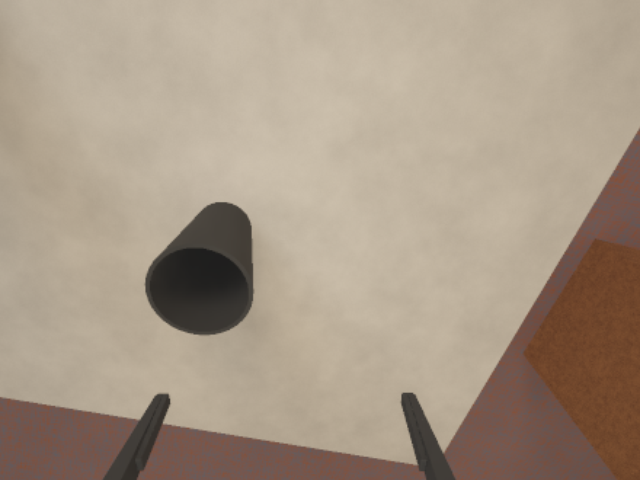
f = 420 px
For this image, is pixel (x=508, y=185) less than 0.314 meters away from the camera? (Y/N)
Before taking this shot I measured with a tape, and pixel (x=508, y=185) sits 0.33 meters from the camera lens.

N

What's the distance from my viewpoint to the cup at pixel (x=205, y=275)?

0.303 meters

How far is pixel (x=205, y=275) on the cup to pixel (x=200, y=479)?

1.708 meters

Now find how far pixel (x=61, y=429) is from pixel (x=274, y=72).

1.749 meters

